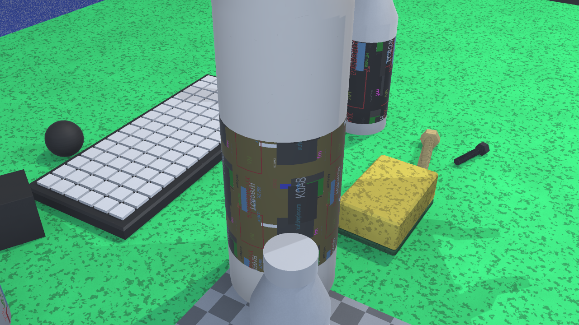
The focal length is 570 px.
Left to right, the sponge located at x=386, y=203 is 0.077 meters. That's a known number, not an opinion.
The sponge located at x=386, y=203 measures 0.077 meters across.
